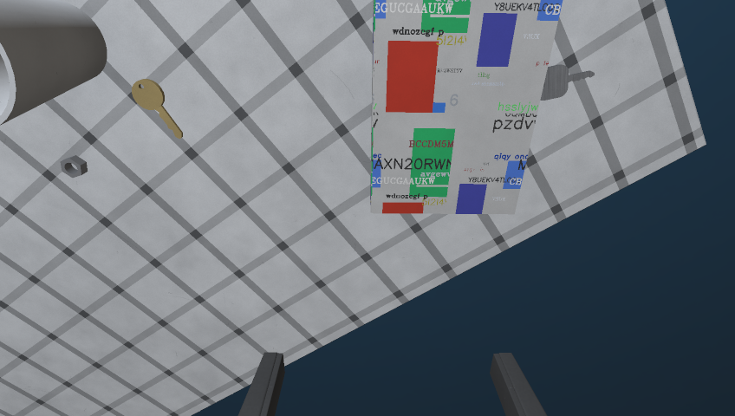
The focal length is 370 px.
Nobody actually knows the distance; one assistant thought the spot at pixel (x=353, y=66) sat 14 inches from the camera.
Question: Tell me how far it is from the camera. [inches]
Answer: Approx. 11.5 inches.

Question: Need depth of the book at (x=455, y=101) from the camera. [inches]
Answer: Approx. 10.9 inches.

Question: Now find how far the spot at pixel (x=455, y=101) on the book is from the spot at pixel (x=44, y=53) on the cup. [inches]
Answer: Approx. 10.3 inches.

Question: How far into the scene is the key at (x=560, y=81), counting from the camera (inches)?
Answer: Approx. 11.6 inches.

